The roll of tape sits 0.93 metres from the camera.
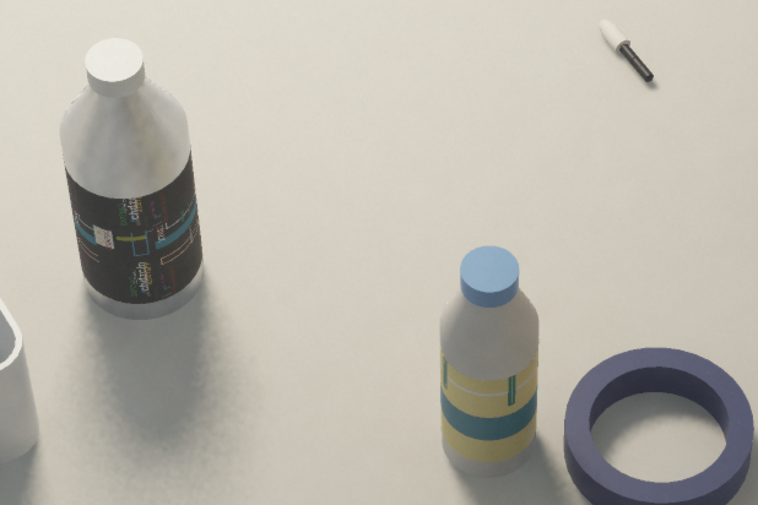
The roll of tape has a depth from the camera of 0.93 metres.
